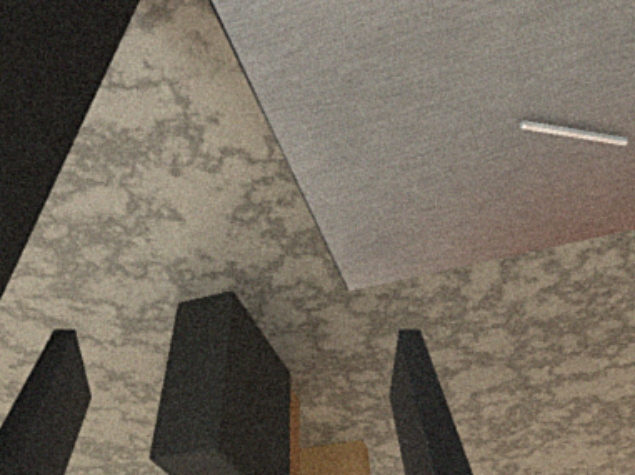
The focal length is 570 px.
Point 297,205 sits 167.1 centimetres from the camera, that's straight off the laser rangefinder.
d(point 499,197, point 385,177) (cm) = 8.2
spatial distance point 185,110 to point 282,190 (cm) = 36.2
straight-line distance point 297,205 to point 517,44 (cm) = 136.1
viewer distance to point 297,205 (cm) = 167.1
